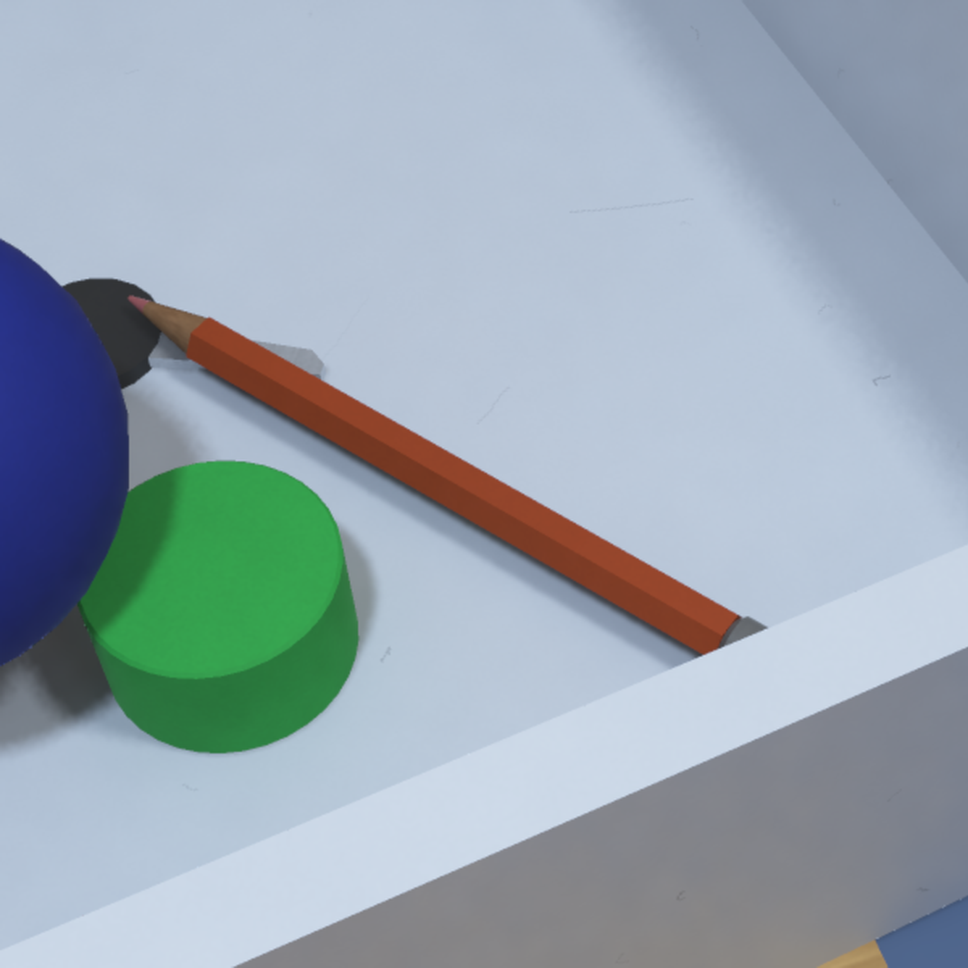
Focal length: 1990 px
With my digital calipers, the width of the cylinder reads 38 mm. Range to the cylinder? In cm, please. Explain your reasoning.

Physical size ≈ 3.8 cm, as given
Edges: (97, 655), (344, 557)
Apparent size = √((344 − 97)² + (655 − 557)²) = 266 px
Distance = focal length × physical size ÷ apparent size = 1990 × 3.8 ÷ 266 = 28.4 cm
